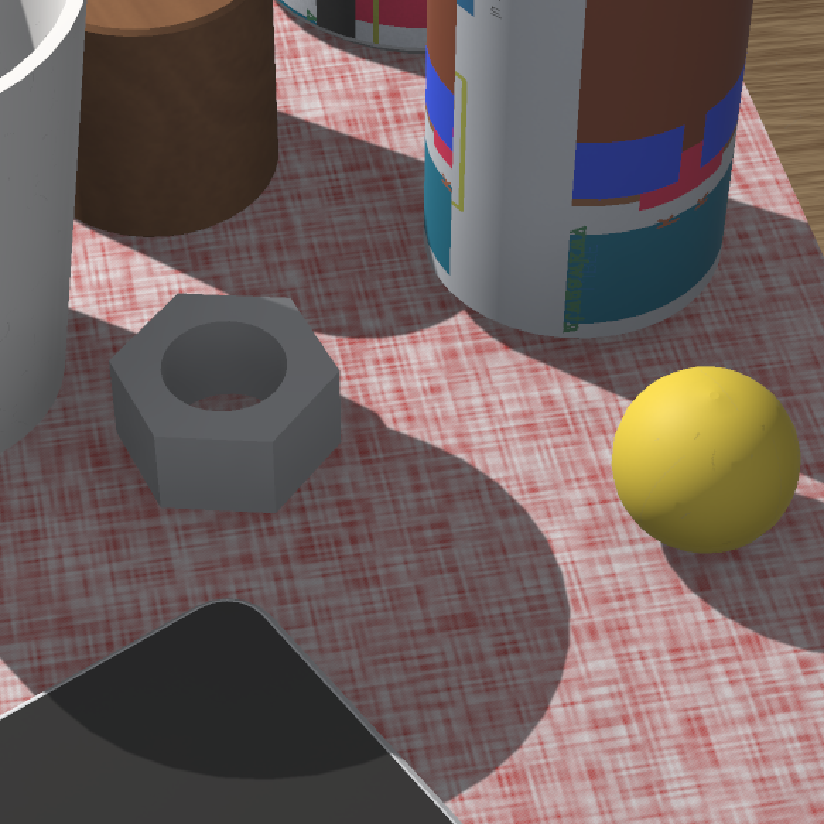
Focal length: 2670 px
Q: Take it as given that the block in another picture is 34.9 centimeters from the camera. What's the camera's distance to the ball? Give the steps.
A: True size ≈ 3.3 cm
Edges: (623, 418), (789, 501)
Size in pixels = √((789 − 623)² + (501 − 418)²) = 186 px
Distance from the camera = focal length × true size ÷ size in pixels = 2670 × 3.3 ÷ 186 = 47.4 cm
